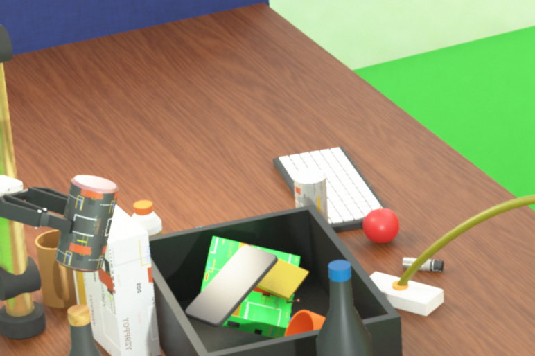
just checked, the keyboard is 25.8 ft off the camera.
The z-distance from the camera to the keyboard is 25.8 ft.
